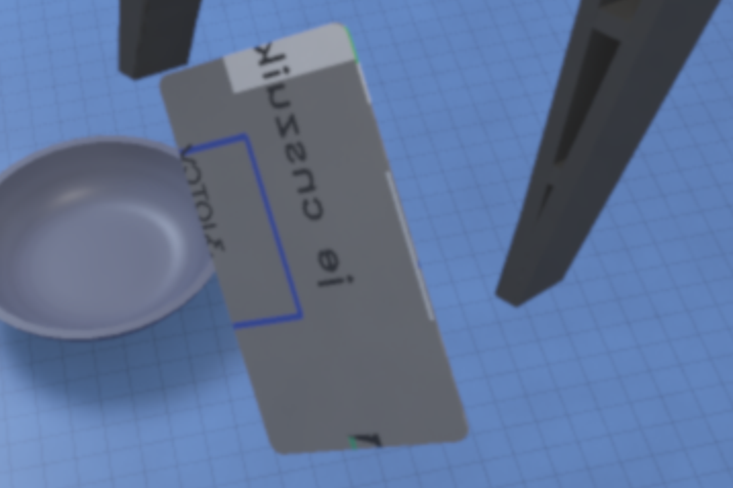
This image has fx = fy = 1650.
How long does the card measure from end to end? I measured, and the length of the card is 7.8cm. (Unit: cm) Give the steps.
Actual size ~ 7.8 cm (your figure)
No estimate is needed, so the answer is 7.8 cm.
